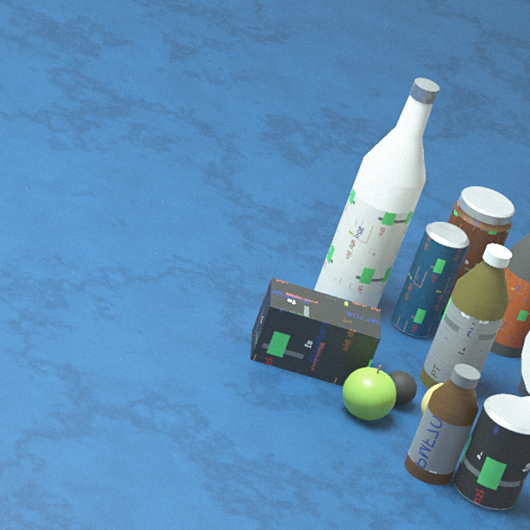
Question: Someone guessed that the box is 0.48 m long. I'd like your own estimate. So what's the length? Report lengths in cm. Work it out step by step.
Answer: Depth: about 435.1 cm
Endpoints: (257, 317), (374, 352)
Apparent size = sqrt((374 - 257)^2 + (352 - 317)^2) = 122 px
Focal length: about 3870 px
Real size = depth * apparent size / focal length = 435.1 * 122 / 3870 = 13.7 cm
